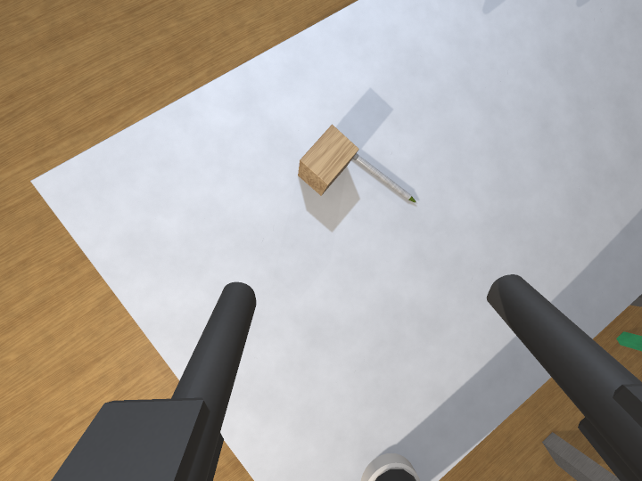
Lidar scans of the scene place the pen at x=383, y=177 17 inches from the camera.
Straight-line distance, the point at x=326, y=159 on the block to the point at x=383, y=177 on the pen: 5.2 inches.
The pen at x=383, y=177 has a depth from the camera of 17 inches.
